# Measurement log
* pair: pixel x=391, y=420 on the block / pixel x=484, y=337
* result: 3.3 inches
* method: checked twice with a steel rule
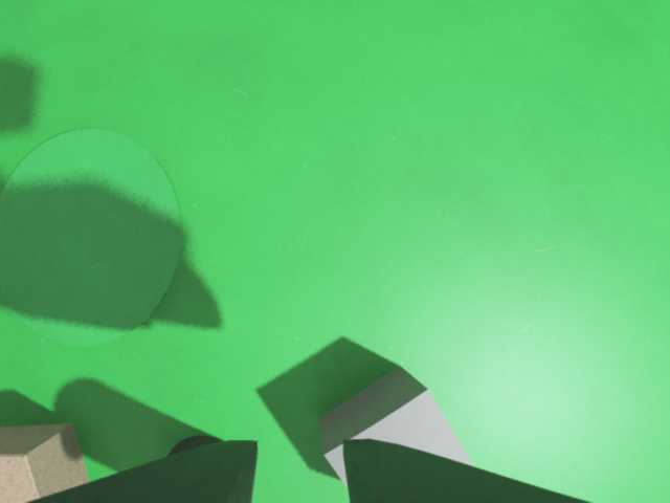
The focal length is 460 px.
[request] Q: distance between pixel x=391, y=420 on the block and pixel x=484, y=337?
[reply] 3.3 inches
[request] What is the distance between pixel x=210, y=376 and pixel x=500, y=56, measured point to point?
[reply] 9.6 inches
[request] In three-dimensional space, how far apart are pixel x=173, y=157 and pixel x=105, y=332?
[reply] 3.9 inches
